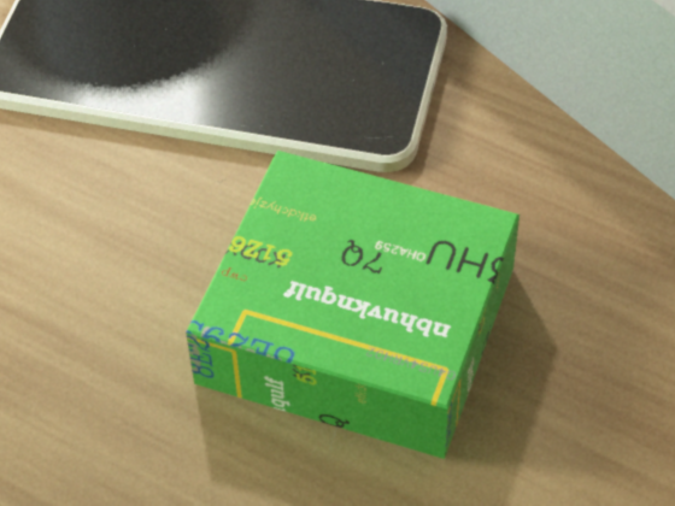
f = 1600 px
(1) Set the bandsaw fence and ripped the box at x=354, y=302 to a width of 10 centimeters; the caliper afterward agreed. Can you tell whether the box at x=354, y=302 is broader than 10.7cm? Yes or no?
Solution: No.
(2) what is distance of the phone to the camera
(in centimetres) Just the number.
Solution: 67.6
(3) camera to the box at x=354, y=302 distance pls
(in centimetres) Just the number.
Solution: 56.8
